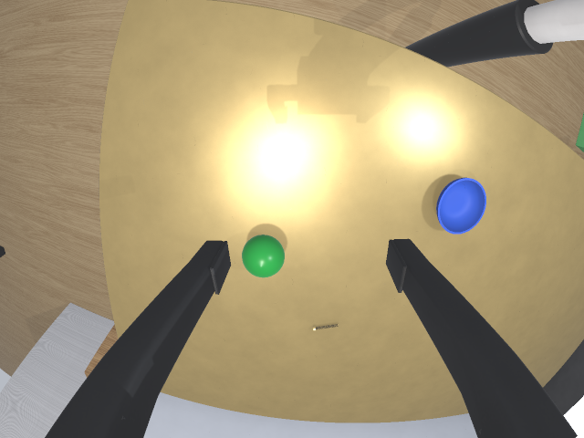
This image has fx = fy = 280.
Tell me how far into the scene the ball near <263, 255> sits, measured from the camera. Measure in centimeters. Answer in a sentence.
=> The z-distance from the camera to the ball near <263, 255> is 32.7 cm.
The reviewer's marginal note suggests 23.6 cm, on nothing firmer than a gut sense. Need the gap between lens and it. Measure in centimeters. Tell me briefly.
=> The camera depth at the ball near <263, 255> is 32.7 cm.
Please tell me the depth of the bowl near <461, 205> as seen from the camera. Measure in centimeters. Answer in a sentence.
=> The z-distance from the camera to the bowl near <461, 205> is 34.8 cm.
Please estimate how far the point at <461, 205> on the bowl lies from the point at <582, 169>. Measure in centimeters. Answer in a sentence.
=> The direct distance between the point at <461, 205> on the bowl and the point at <582, 169> works out to 31.4 cm.
